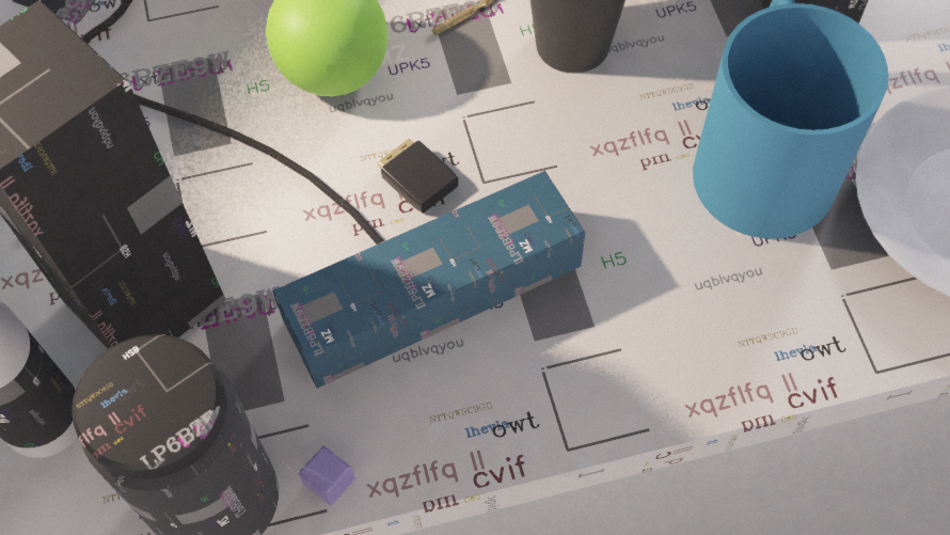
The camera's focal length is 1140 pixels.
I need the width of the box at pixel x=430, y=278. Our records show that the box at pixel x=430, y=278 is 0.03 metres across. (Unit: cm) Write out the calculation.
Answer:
True size ≈ 3.0 cm (as stated)
There's nothing to calculate: the width is 3.0 cm.
